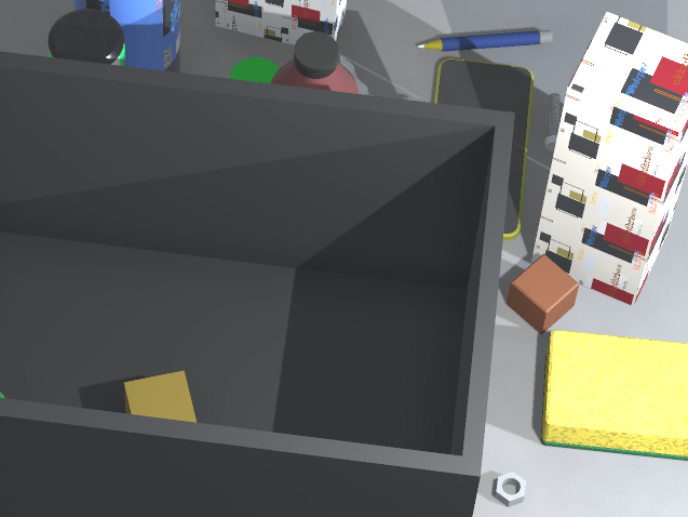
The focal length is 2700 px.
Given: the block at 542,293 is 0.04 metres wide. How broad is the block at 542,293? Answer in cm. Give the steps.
Real size ~ 4.0 cm (given)
So the width is 4.0 cm.
